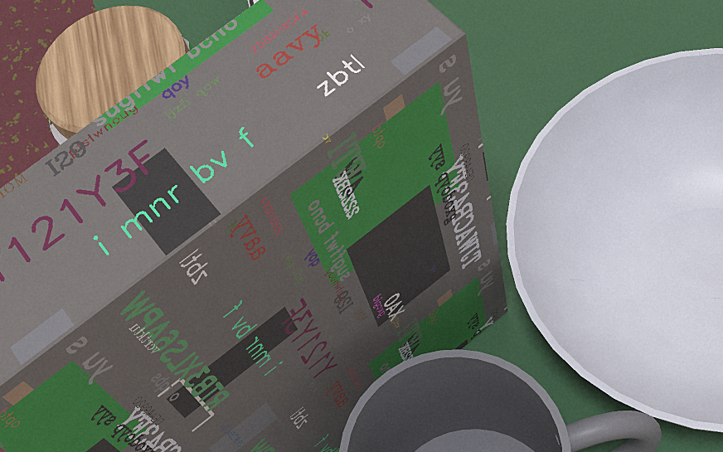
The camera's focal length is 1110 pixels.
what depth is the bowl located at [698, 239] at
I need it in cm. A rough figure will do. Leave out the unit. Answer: 51
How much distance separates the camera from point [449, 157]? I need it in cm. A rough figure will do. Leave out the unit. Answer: 38
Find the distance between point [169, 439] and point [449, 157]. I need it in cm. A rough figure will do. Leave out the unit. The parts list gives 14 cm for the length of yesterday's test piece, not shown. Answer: 14
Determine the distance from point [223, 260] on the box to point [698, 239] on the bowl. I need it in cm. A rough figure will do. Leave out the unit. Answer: 26
